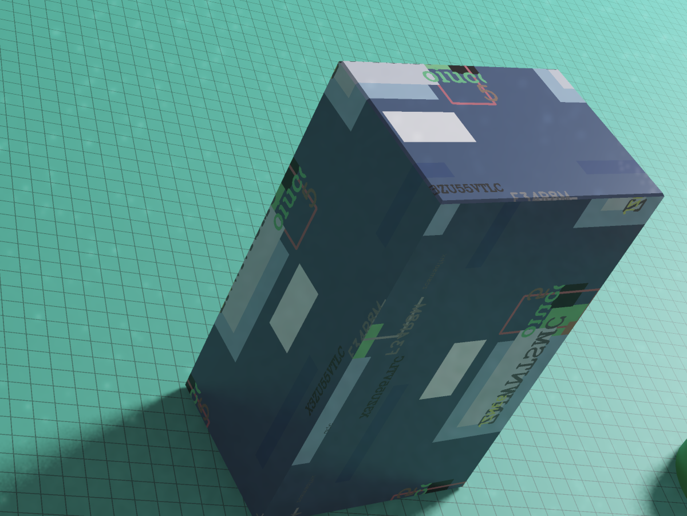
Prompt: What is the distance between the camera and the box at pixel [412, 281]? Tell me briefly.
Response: The box at pixel [412, 281] has a depth from the camera of 42.9 centimeters.

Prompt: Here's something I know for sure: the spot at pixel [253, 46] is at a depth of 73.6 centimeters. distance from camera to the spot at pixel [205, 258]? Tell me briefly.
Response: Along the camera's viewing axis, the spot at pixel [205, 258] is 59.4 centimeters out.

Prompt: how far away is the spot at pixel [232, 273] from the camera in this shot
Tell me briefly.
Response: The spot at pixel [232, 273] has a depth from the camera of 59.4 centimeters.

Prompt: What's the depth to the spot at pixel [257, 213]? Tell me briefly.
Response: The distance between the lens and the spot at pixel [257, 213] is 63.1 centimeters.

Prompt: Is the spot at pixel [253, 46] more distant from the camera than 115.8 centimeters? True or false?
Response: false

